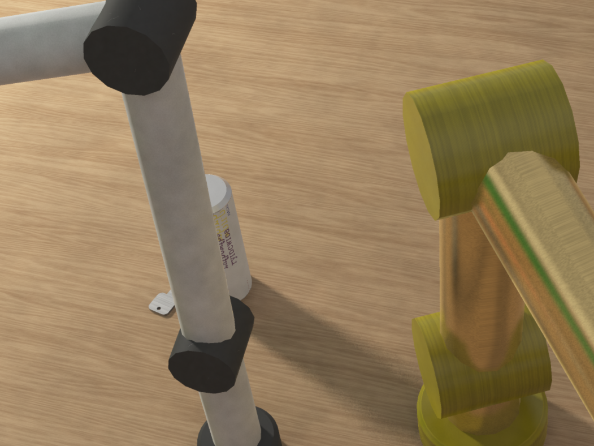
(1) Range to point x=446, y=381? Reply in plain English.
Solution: Roughly 101.9 cm.
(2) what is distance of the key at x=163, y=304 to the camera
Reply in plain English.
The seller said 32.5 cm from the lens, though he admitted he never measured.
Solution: Depth: 127.4 cm.
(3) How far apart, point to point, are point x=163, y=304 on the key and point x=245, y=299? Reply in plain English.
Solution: That's roughly 8 cm.
